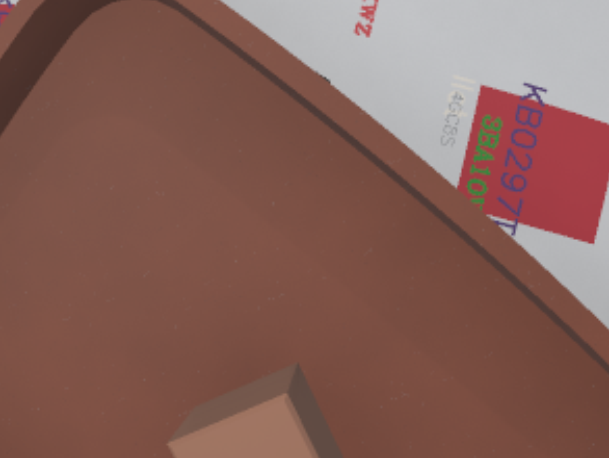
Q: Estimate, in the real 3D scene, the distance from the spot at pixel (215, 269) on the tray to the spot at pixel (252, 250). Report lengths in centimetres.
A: 1.3 centimeters.
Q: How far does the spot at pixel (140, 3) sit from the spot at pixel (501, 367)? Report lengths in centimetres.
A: 16.8 centimeters.
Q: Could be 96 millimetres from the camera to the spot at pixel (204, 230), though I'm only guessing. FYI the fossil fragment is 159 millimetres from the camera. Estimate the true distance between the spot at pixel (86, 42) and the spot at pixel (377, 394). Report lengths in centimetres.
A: 15.2 centimeters.
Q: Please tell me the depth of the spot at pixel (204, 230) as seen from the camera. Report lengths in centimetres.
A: 20.6 centimeters.
